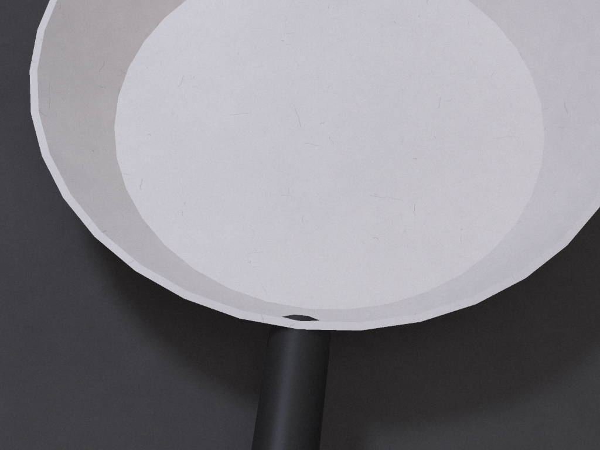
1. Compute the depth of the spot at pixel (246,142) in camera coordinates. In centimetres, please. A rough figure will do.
44
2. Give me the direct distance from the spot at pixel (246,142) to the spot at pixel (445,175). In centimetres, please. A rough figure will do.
9
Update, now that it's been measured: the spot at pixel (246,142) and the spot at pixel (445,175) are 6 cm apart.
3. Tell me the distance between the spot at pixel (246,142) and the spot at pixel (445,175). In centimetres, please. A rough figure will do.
6
